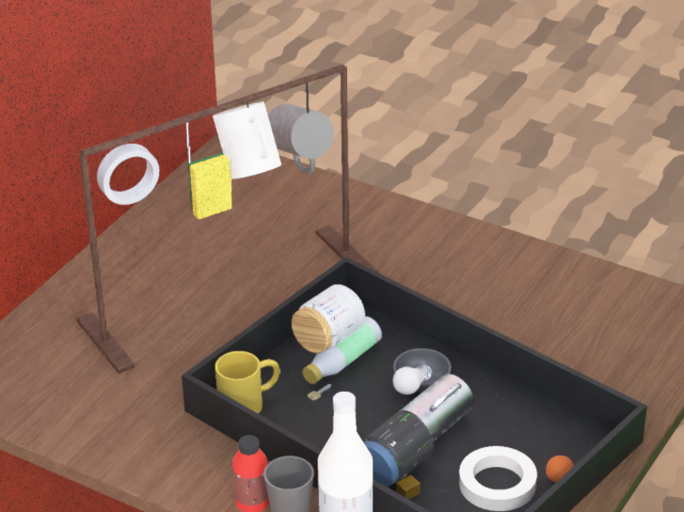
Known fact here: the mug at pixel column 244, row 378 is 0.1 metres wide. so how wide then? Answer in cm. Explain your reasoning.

Physical span = 10.0 cm (your figure)
No estimate is needed, so the answer is 10.0 cm.
